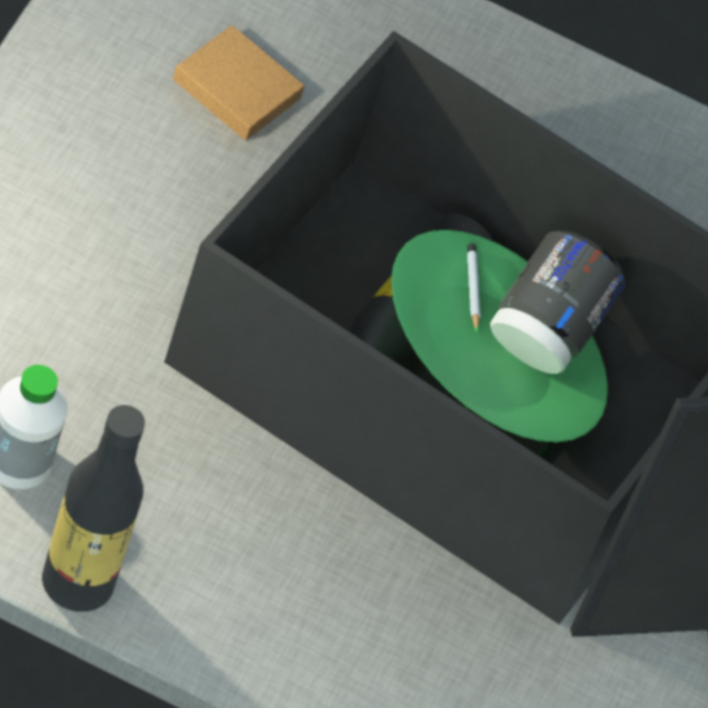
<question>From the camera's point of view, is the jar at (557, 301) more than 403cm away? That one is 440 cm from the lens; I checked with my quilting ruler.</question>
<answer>yes</answer>
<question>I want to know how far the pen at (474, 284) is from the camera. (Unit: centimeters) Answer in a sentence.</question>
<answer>The depth is 447cm.</answer>
